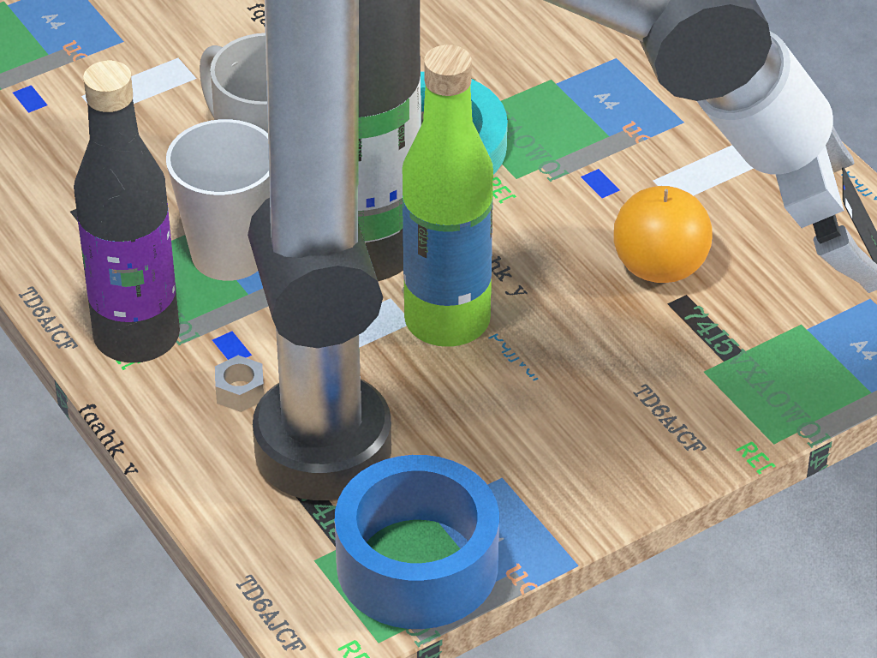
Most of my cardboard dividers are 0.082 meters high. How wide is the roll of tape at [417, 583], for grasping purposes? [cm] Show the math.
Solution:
Distance ≈ 170.2 cm
Edges: (336, 541), (498, 541)
Size in pixels = 498 - 336 = 162 px
Focal length ≈ 2740 px
True size = distance × size in pixels / focal length = 170.2 × 162 / 2740 = 10.1 cm
